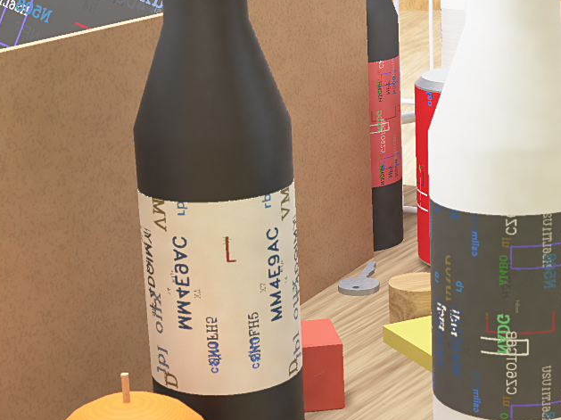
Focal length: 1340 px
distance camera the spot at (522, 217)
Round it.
~45 centimetres.

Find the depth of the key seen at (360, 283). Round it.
~74 centimetres.

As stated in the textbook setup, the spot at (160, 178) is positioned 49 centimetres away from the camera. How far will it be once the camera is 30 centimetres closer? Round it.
19 centimetres.

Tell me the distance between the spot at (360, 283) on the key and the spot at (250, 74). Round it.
~28 centimetres.

